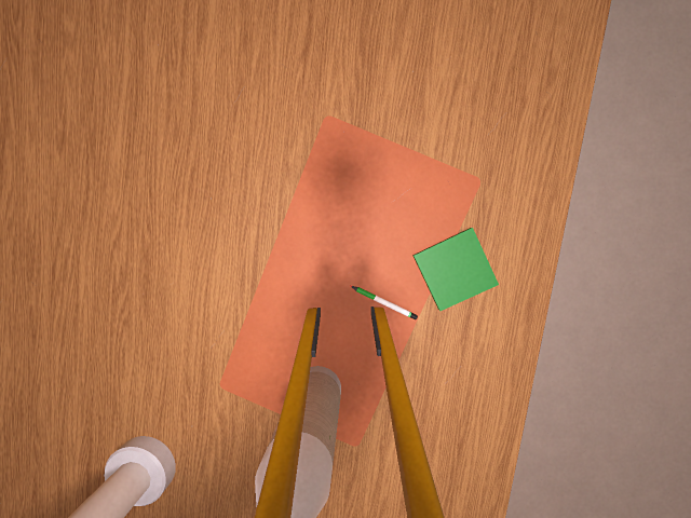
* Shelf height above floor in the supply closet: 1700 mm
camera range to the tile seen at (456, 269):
325 mm
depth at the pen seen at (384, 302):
334 mm
